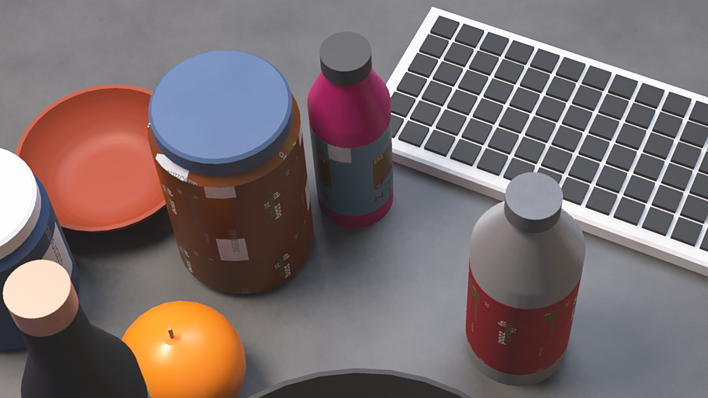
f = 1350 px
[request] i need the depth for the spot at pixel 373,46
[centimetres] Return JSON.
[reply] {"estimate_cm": 97.2}
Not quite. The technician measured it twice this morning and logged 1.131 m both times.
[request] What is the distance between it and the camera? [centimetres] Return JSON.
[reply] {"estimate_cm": 113.1}
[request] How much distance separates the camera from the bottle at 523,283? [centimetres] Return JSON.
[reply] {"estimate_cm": 84}
